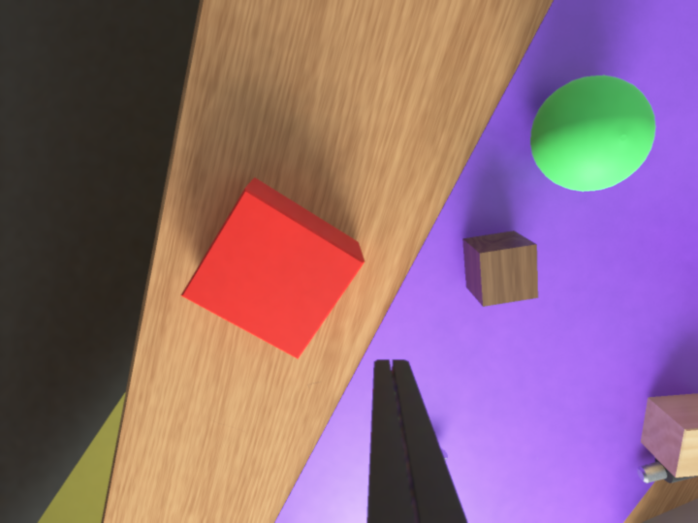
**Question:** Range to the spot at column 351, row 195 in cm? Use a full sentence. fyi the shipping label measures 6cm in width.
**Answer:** The camera is separated from the spot at column 351, row 195 by 23.5cm.

